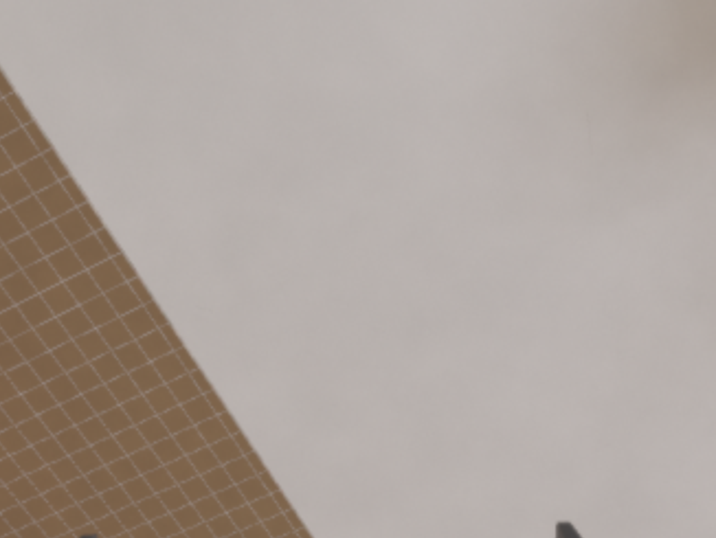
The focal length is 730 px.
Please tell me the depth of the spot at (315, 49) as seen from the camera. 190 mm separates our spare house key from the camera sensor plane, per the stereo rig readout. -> around 227 mm
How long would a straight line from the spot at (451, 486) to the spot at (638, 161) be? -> around 141 mm
